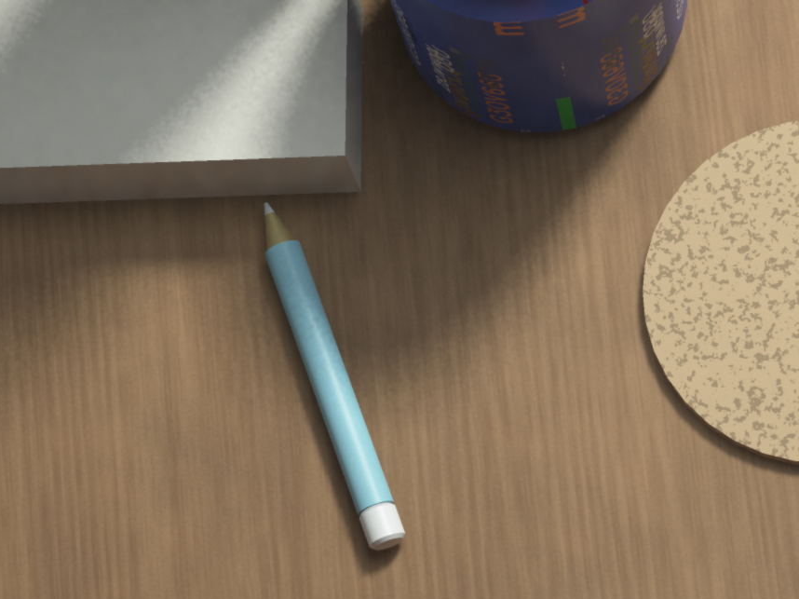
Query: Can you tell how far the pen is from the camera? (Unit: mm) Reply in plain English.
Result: Measured from the camera, the pen is 798mm away.
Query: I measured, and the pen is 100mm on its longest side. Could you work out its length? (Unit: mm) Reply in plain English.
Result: The true length of the pen, not its pixel size, is 100mm.
